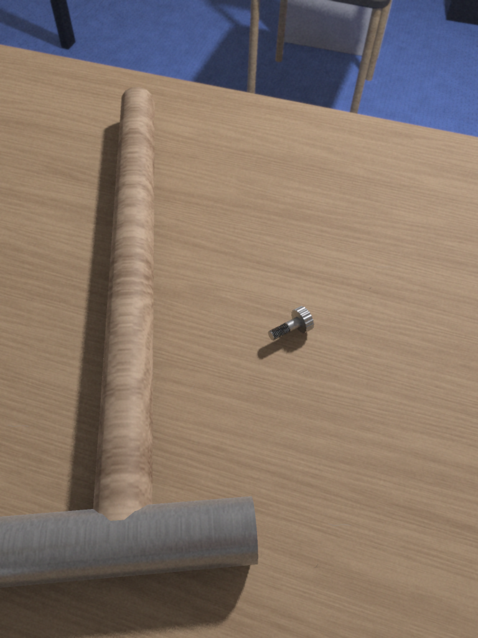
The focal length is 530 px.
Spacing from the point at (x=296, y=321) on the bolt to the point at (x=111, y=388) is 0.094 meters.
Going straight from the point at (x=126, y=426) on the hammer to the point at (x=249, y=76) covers 1.679 meters.
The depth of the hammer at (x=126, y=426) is 0.21 meters.
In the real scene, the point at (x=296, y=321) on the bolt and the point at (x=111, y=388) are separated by 0.094 meters, point to point.
